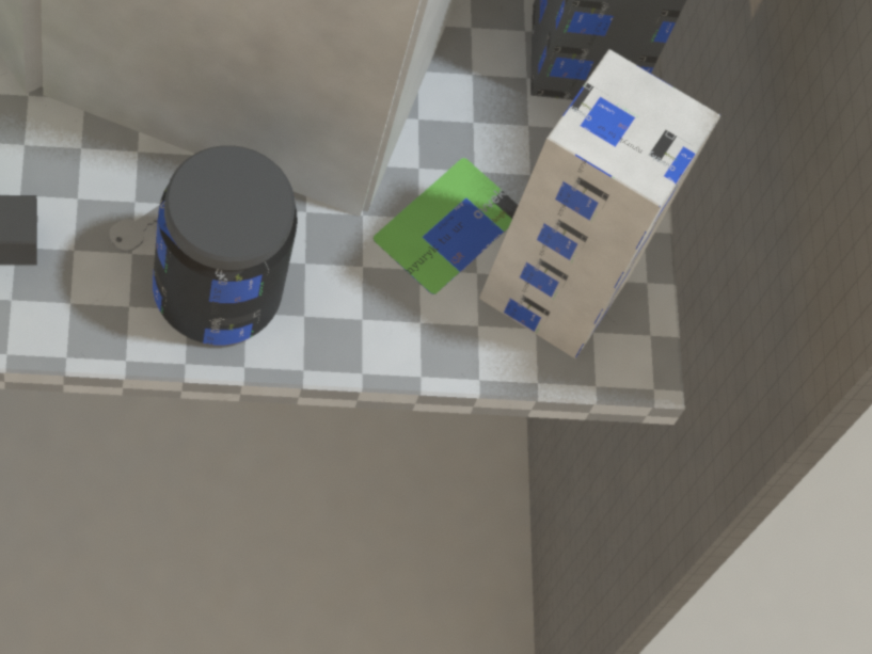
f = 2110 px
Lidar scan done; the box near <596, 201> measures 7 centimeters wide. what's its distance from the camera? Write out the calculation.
True size = 7.0 cm (from the question)
Opposite edges: (533, 170), (651, 237)
Size in the image = sqrt((651 - 533)^2 + (237 - 170)^2) = 136 px
Distance from the camera = focal length * true size / size in the image = 2110 * 7.0 / 136 = 108.6 cm
